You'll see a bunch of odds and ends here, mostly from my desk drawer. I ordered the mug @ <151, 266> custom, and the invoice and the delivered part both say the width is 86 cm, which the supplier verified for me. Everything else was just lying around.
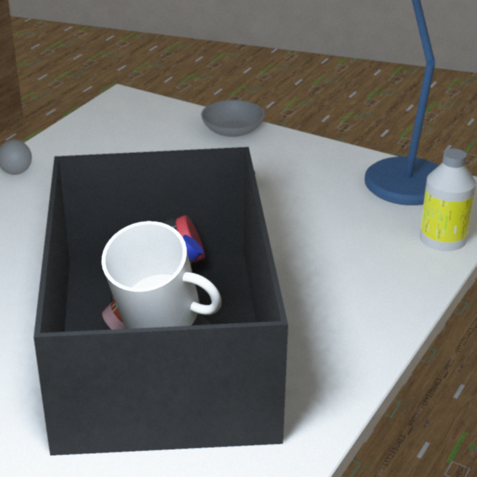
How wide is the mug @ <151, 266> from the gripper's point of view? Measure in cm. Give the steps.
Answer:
86 cm can't be right, so I'll go by the picture.
Distance ≈ 103.5 cm
Edges: (112, 293), (189, 264)
Span in the image = √((189 - 112)² + (293 - 264)²) = 82 px
Focal length ≈ 1000 px
Real span = distance × span in the image / focal length = 103.5 × 82 / 1000 = 8.5 cm
